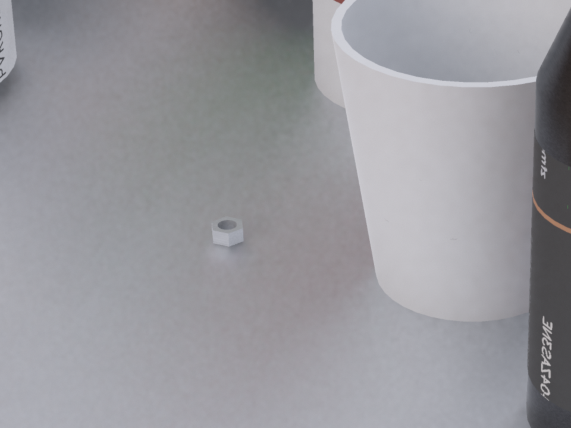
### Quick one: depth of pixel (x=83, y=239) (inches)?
28.4 inches

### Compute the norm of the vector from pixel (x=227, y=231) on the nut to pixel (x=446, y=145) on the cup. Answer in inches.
4.1 inches

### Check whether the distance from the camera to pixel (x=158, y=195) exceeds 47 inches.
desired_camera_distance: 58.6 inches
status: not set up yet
no

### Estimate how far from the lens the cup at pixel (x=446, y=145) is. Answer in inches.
24.9 inches

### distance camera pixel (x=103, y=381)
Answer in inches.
25.6 inches

